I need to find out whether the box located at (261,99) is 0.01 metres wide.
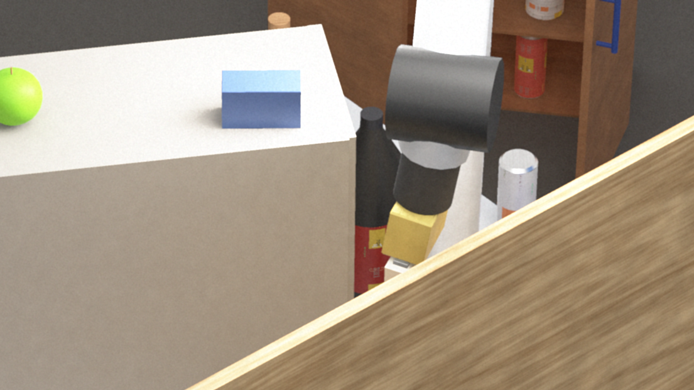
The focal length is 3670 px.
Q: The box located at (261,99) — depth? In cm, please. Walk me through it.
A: True size: about 9.4 cm
Edges: (222, 99), (301, 99)
Apparent size = 301 - 222 = 79 px
Distance = focal length * true size / apparent size = 3670 * 9.4 / 79 = 436.7 cm
